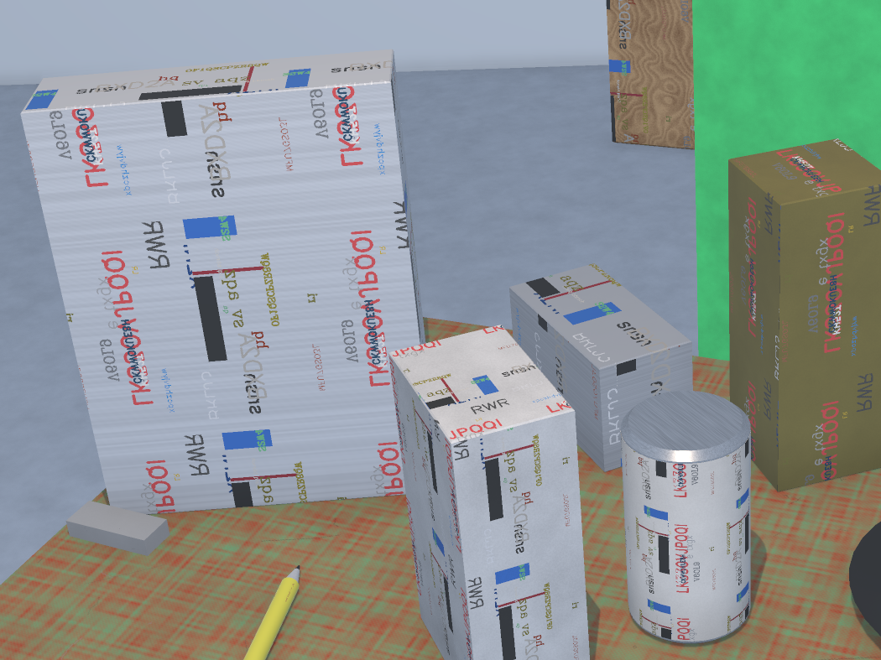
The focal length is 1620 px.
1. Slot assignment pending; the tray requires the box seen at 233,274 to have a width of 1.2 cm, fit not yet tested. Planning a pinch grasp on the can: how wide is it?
Looks like 6.4 cm.
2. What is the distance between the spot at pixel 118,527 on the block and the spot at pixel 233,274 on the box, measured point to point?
My estimate is 17.6 cm.
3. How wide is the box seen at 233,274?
Close to 20.5 cm.
